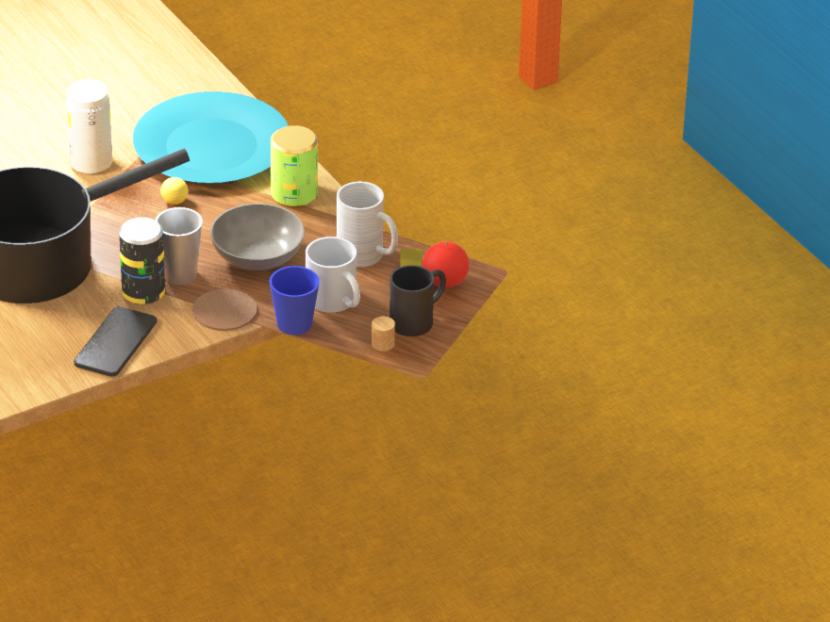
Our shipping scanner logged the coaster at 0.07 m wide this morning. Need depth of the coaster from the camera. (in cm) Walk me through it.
True size = 7.0 cm (your figure)
Edge pixels: (192, 310), (256, 310)
Size in pixels = 256 - 192 = 64 px
Focal length ≈ 3360 px
Depth = focal length × true size / size in pixels = 3360 × 7.0 / 64 = 367.5 cm
